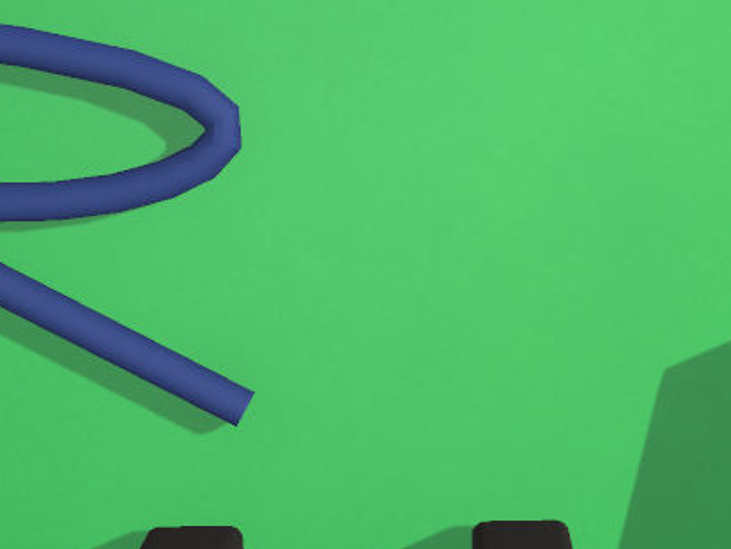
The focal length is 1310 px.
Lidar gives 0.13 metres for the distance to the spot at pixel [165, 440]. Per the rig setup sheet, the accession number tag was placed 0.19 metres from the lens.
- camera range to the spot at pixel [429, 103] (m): 0.12
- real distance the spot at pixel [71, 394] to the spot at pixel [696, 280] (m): 0.06
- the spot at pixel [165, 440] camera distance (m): 0.13
